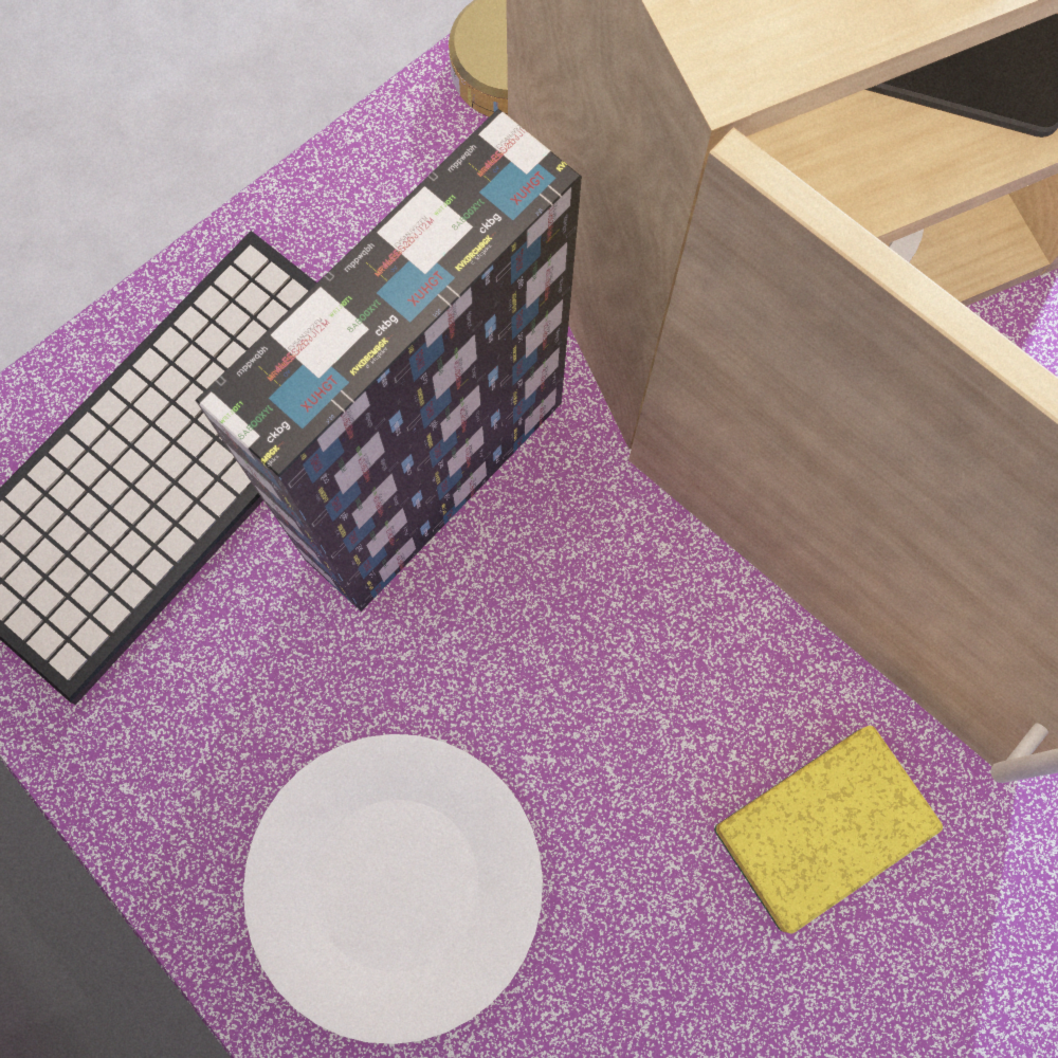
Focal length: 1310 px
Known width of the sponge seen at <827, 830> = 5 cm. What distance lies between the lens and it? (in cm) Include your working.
Physical size = 5.0 cm (your figure)
Endpoints: (791, 775), (865, 883)
Size in pixels = √((865 - 791)² + (883 - 775)²) = 131 px
Depth = focal length × physical size / size in pixels = 1310 × 5.0 / 131 = 50.0 cm
